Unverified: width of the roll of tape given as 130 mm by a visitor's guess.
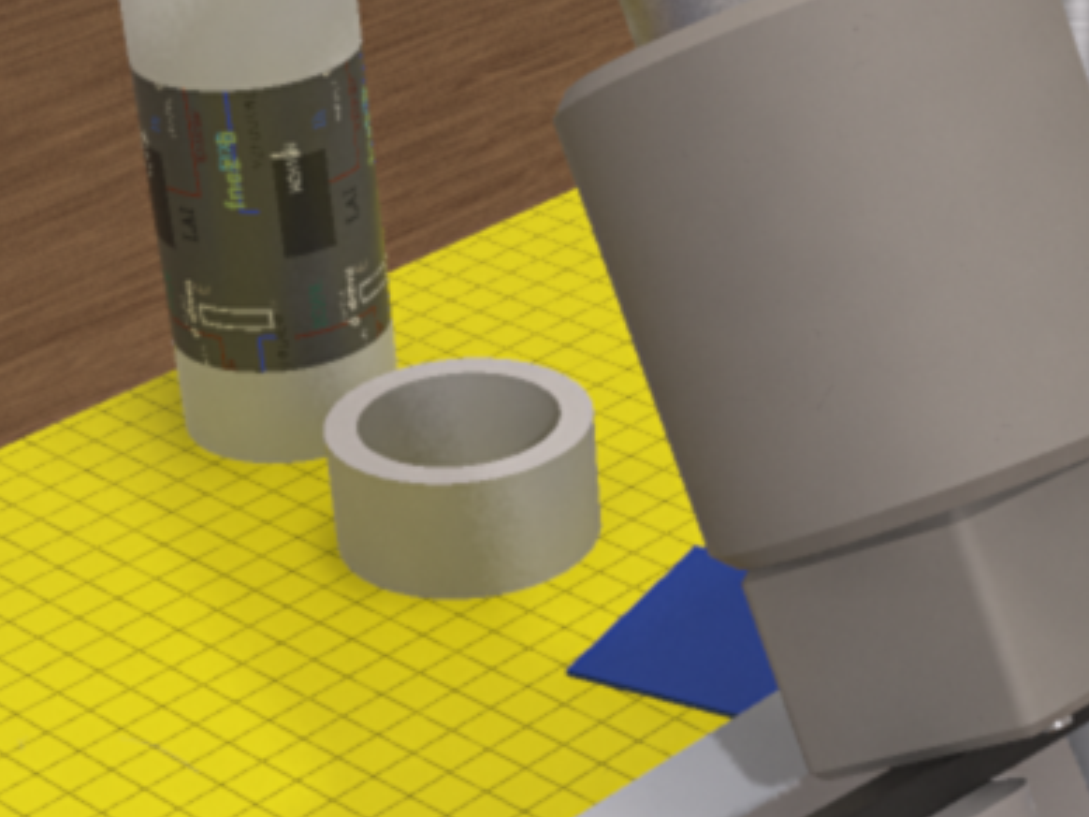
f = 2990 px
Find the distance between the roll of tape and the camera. 1073 mm
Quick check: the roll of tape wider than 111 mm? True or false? False
